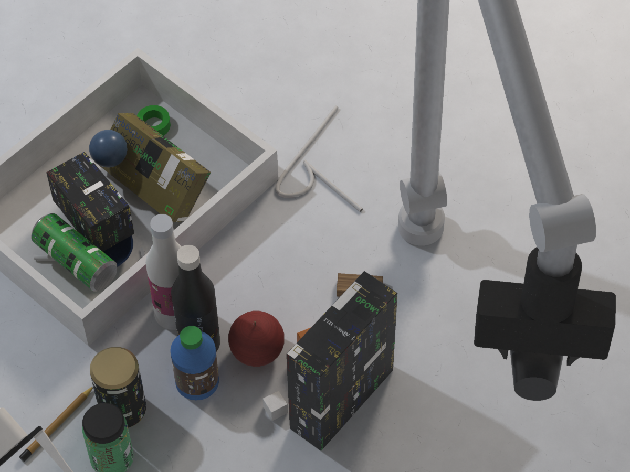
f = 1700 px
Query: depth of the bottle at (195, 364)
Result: 233 cm.
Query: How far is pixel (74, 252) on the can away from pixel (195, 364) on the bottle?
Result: 27 cm.
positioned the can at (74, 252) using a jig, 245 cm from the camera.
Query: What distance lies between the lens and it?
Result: 245 cm.
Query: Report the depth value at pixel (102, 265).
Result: 244 cm.
